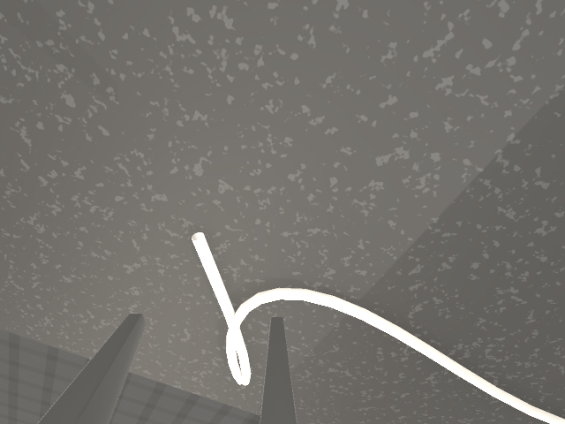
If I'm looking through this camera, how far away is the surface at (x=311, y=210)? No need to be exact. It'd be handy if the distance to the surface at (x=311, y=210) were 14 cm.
~15 cm
